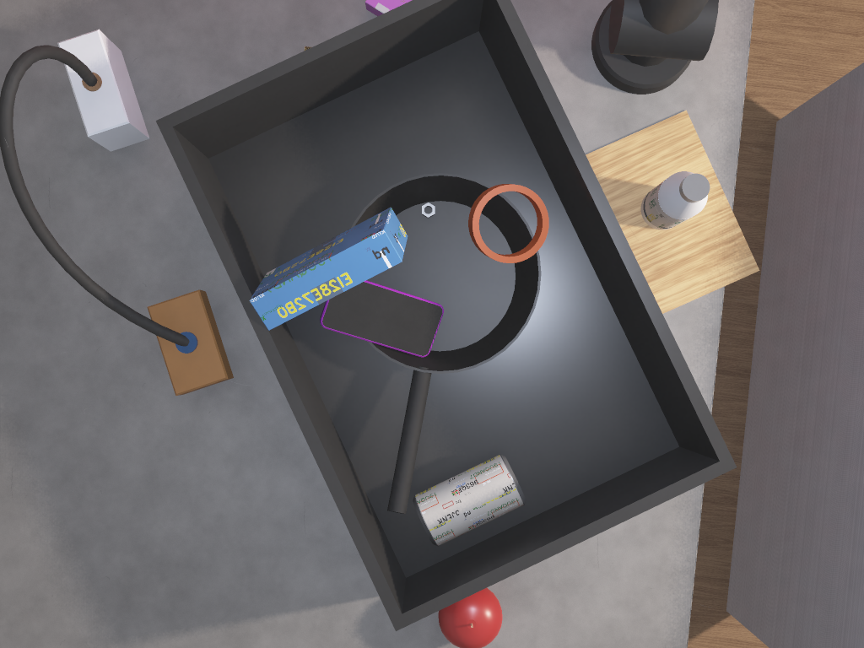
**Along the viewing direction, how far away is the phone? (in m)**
About 1.148 meters.

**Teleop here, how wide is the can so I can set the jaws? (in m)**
About 0.064 meters.

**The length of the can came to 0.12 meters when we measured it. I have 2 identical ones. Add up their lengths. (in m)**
0.24 meters.

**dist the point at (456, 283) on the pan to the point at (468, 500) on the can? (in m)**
About 0.264 meters.

